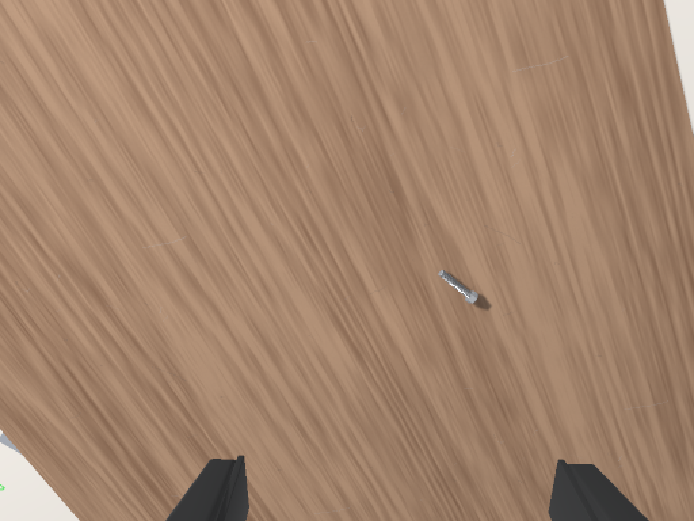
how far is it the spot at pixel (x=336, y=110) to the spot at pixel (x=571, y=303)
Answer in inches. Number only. 4.9
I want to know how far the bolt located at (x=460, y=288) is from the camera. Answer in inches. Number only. 7.7
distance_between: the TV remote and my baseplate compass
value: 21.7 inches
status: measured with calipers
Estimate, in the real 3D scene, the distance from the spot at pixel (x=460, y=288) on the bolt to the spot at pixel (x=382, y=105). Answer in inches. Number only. 3.1
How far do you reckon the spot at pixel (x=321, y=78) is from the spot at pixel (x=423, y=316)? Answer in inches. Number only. 4.1
